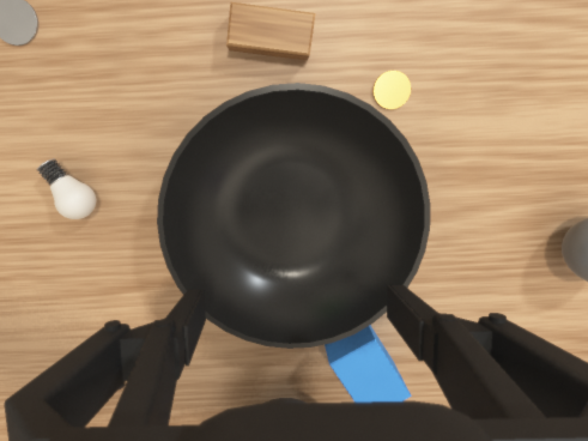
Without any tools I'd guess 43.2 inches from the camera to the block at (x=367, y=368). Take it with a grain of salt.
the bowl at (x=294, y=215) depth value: 8.9 inches.
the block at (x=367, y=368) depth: 8.7 inches.
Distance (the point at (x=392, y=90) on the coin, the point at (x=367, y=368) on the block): 6.1 inches.
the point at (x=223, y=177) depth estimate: 8.5 inches.
